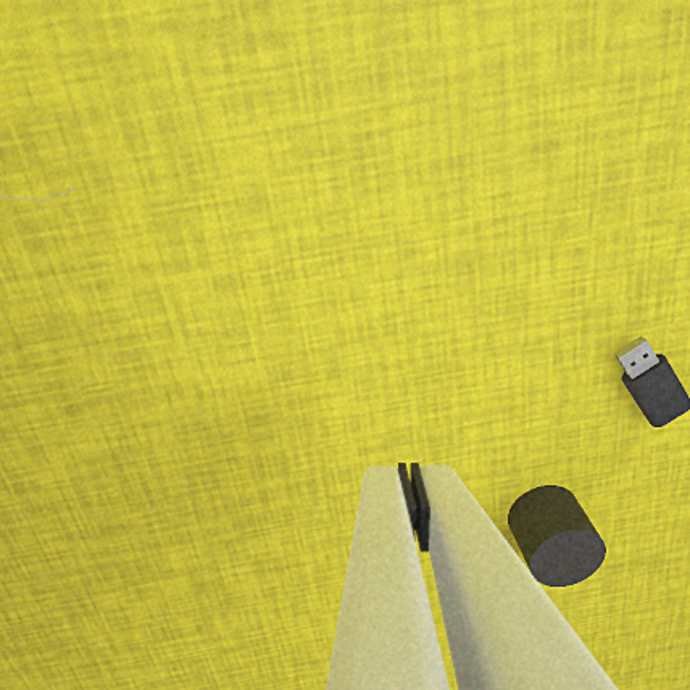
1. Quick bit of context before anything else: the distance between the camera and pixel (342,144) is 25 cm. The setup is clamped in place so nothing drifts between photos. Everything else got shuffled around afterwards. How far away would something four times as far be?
100 cm
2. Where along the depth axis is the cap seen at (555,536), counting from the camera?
31.5 cm
